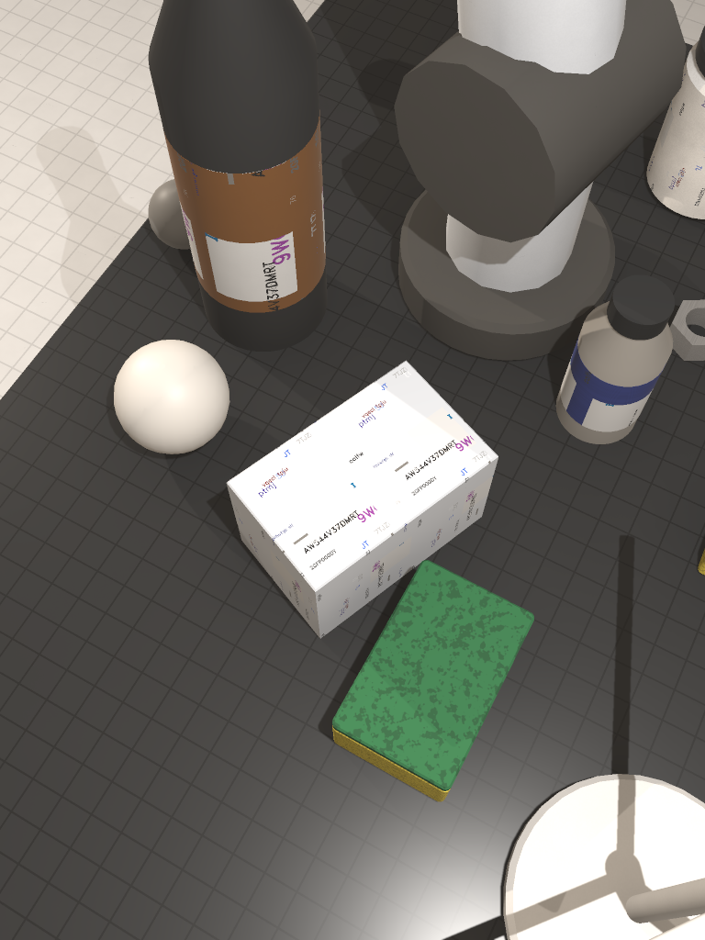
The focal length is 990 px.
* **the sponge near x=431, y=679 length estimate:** 0.099 m
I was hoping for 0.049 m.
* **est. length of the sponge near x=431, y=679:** 0.099 m
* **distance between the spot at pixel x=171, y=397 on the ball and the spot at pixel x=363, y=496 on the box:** 0.119 m
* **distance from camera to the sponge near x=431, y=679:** 0.467 m
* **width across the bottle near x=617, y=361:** 0.045 m
